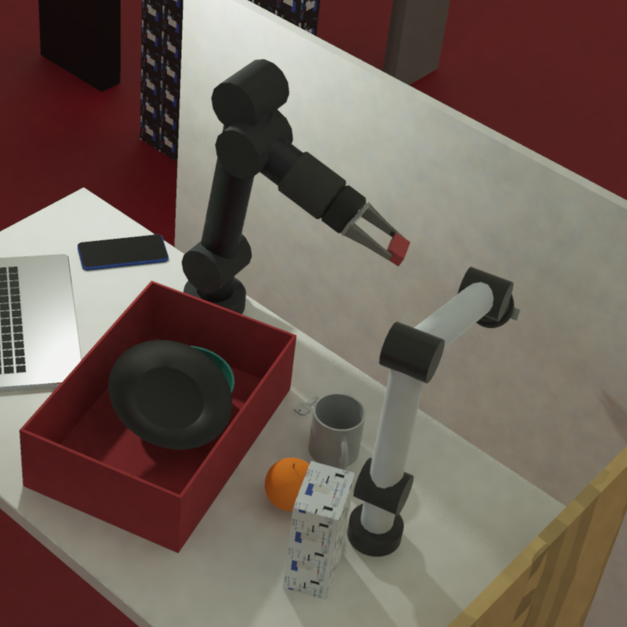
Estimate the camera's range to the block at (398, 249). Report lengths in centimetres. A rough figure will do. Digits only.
202
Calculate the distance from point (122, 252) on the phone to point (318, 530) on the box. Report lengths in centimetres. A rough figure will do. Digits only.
80
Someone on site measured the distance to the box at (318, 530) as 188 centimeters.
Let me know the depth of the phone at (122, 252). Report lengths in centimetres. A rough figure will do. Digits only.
250
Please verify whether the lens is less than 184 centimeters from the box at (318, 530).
no
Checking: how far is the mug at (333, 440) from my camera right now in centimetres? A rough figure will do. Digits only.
212
